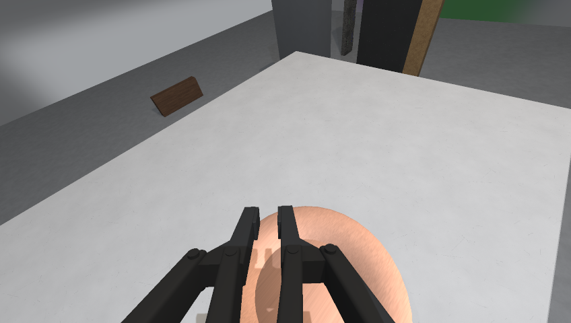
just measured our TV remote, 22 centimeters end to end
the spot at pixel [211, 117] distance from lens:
65.4 centimeters
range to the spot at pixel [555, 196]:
35.6 centimeters
